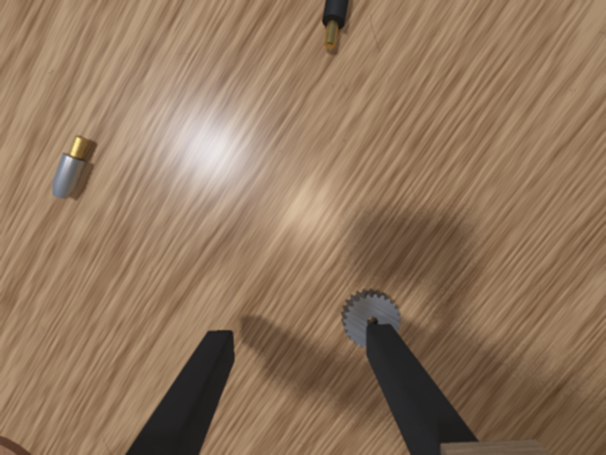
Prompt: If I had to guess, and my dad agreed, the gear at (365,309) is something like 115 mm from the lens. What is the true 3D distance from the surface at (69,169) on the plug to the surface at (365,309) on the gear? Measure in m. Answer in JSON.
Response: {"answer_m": 0.167}

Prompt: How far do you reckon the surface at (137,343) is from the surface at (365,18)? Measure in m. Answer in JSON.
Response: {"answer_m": 0.216}

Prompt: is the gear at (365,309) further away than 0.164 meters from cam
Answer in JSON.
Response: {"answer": false}

